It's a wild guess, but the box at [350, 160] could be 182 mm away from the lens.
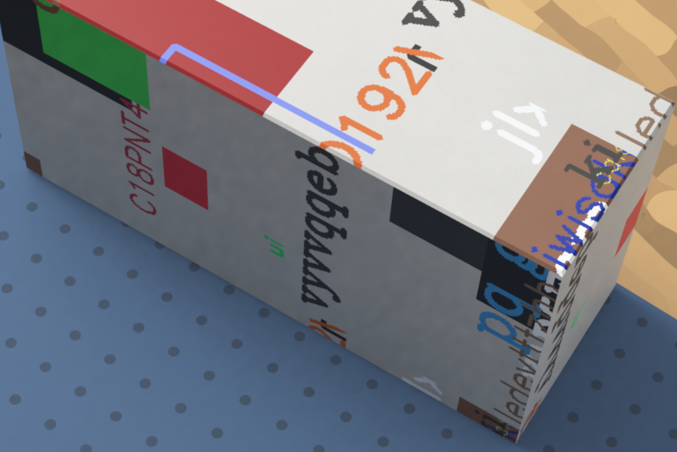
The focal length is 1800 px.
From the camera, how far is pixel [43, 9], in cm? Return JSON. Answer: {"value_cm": 47.2}
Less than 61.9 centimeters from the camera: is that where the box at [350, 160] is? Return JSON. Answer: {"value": true}
